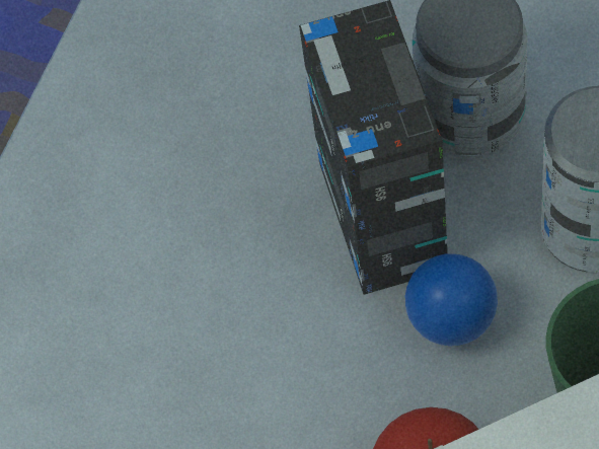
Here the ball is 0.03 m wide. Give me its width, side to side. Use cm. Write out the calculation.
Physical size = 3.0 cm (given)
Answer: 3.0 cm
